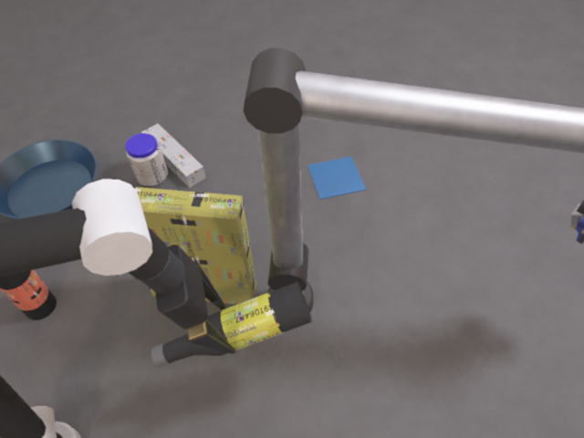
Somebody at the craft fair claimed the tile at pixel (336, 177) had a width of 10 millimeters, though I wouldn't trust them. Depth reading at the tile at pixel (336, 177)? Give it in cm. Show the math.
Actual span ≈ 10.5 cm
Endpoints: (314, 182), (357, 173)
Span in the image = √((357 - 314)² + (182 - 173)²) = 44 px
Focal length ≈ 510 px
Depth = focal length × actual span / span in the image = 510 × 10.5 / 44 = 121.7 cm
